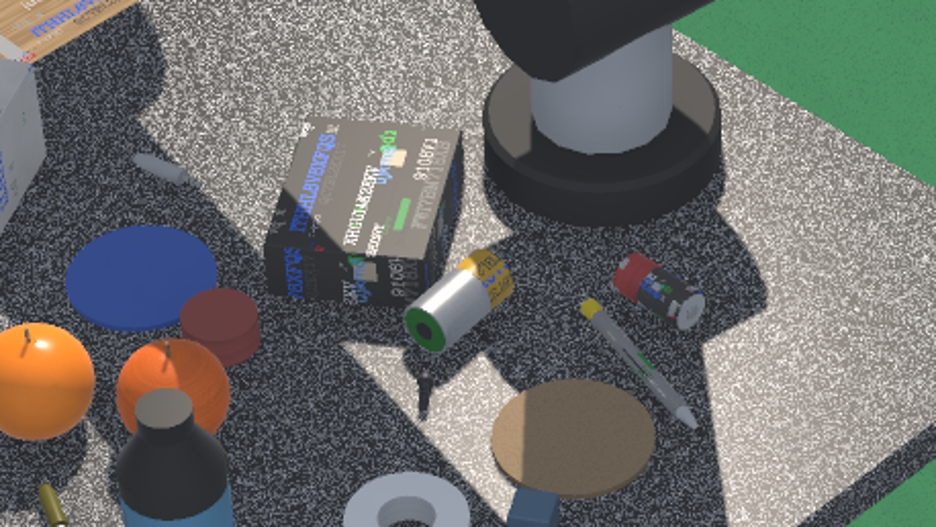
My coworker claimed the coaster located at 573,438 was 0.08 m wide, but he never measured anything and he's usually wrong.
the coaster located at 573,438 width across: 0.09 m
